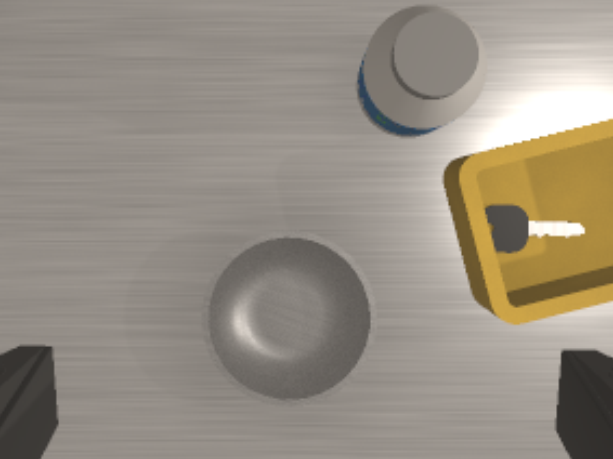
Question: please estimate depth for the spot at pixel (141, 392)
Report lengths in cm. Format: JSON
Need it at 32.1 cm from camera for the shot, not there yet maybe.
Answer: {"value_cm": 41.9}

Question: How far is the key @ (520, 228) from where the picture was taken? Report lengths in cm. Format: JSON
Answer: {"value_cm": 40.7}

